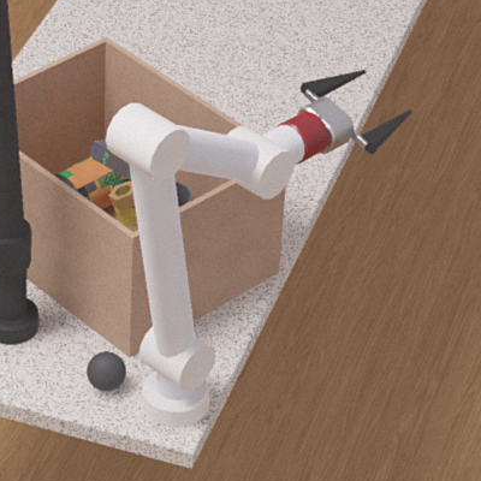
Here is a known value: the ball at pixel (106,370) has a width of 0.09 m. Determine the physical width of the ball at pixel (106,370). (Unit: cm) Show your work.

Real span ≈ 9.0 cm (from the question)
Answer: 9.0 cm
